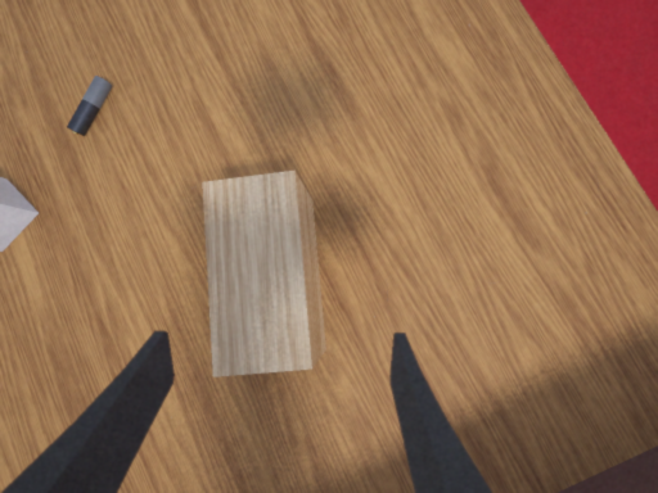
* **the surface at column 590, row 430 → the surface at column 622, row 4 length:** 114.6 cm
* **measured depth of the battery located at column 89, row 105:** 32 cm
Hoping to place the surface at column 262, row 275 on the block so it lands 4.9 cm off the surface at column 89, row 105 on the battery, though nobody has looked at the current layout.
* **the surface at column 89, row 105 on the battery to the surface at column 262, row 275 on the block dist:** 23 cm
